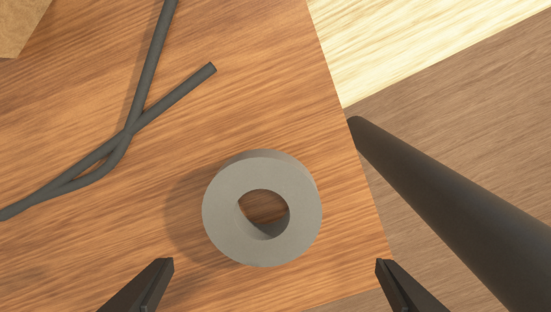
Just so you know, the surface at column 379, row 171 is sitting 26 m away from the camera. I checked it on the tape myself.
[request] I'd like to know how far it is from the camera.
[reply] It looks closer to 26 in, so I'd double-check that 26 m.
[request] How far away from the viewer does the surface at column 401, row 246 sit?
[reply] about 46 in
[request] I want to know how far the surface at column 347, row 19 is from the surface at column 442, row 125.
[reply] about 40 in
